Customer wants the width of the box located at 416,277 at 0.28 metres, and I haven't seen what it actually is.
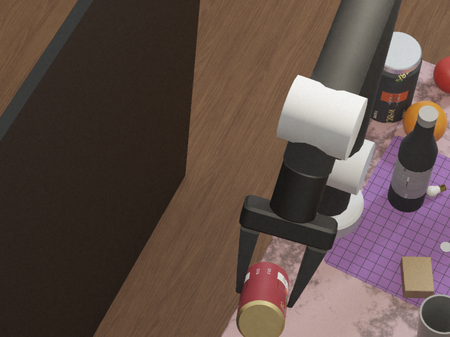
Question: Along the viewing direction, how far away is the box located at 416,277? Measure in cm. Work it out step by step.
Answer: True span ≈ 5.0 cm
Endpoints: (401, 278), (432, 275)
Apparent span = √((432 - 401)² + (278 - 275)²) = 31 px
Focal length ≈ 1750 px
Depth = focal length × true span / apparent span = 1750 × 5.0 / 31 = 282.3 cm
